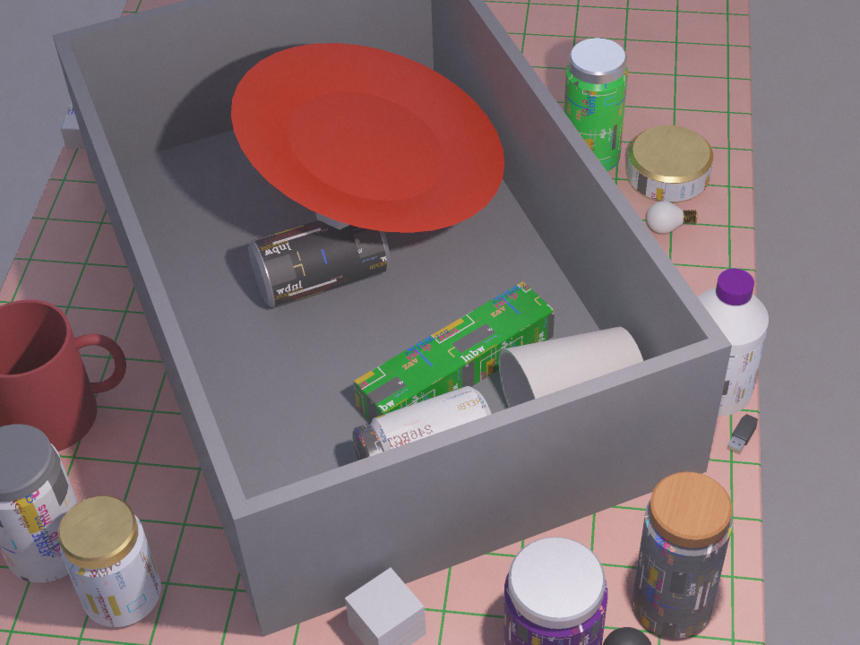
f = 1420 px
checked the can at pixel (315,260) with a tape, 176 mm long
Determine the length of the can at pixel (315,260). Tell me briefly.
176 mm end to end.
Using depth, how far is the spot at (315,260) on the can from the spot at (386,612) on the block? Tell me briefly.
Straight line: 509 mm.
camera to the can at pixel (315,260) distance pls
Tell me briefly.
Depth: 1825 mm.
